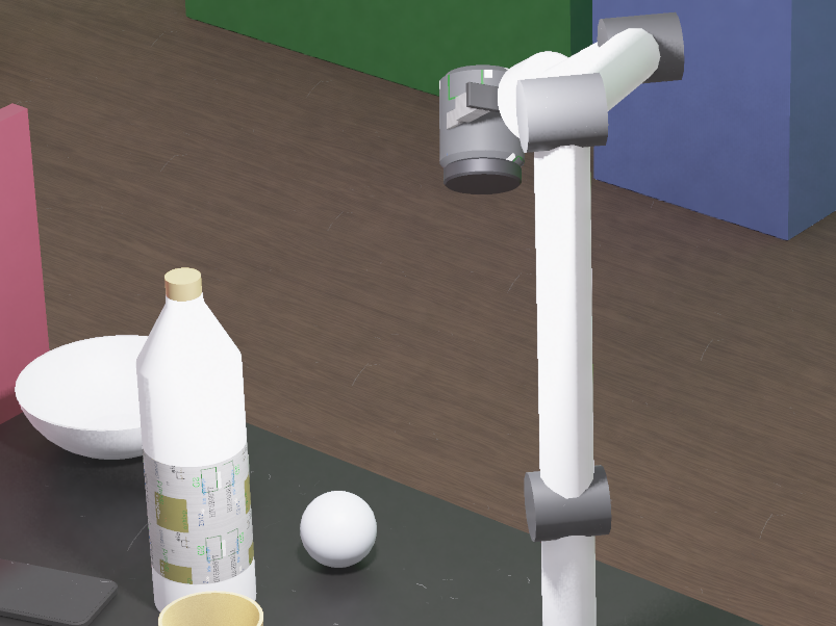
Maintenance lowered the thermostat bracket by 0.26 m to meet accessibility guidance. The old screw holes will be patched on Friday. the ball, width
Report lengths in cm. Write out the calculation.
Distance from the camera ~ 329.6 cm
Edge pixels: (300, 529), (376, 529)
Apparent size = 376 - 300 = 76 px
Focal length ~ 3820 px
True size = distance from the camera * apparent size / focal length = 329.6 * 76 / 3820 = 6.6 cm
